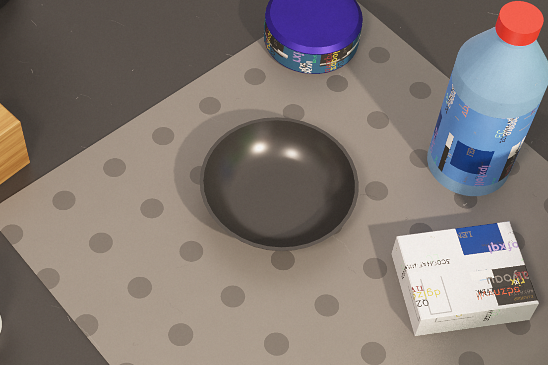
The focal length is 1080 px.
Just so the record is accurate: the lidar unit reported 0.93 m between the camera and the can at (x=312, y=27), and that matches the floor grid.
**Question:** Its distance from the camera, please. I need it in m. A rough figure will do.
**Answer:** 0.93 m.

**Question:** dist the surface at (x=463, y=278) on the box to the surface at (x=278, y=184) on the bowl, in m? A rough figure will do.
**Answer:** 0.17 m.

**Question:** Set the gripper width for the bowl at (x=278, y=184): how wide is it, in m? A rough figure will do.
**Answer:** 0.12 m.

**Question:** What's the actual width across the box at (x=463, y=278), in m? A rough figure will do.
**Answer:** 0.09 m.

